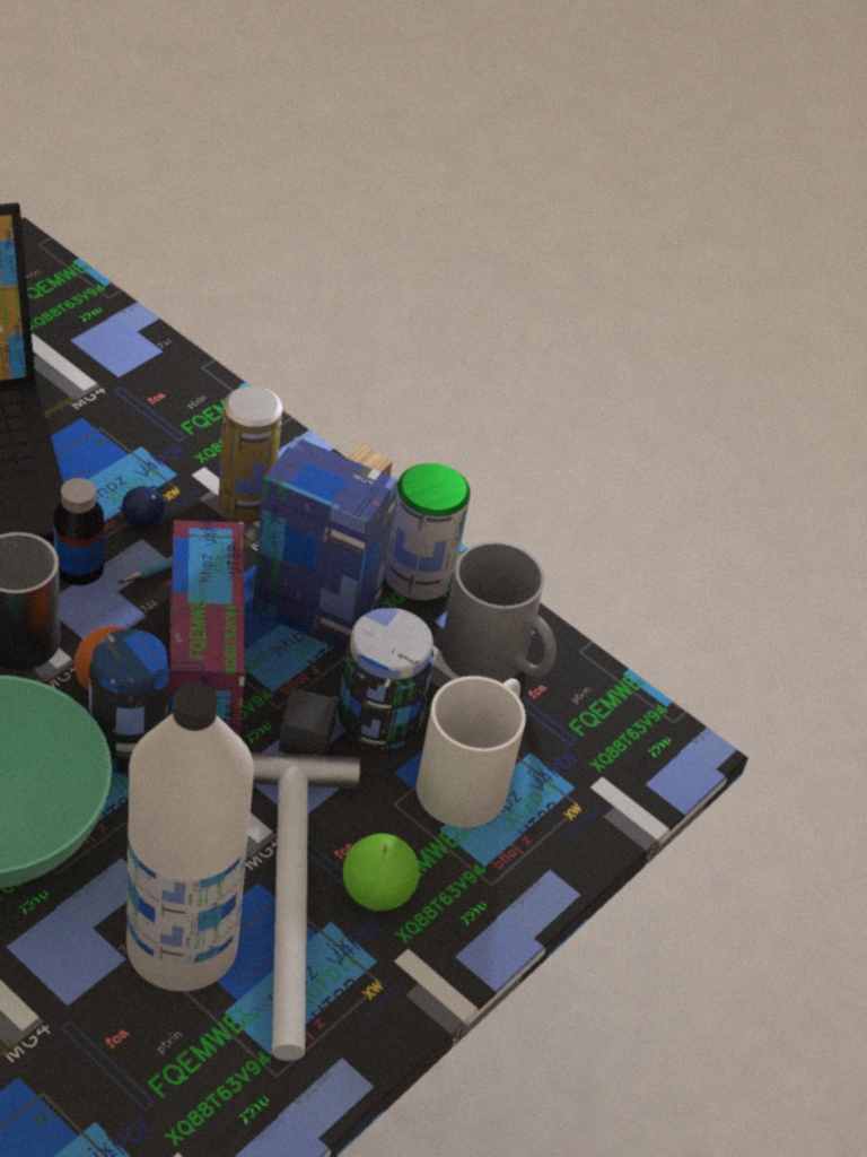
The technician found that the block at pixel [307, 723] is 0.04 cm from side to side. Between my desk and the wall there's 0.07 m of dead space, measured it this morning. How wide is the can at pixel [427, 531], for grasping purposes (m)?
The can at pixel [427, 531]: about 0.06 m.
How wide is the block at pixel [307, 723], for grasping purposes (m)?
About 0.04 m, going by the photo. Is 0.04 cm a typo?
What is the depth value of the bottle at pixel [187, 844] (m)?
That's 1.44 m.
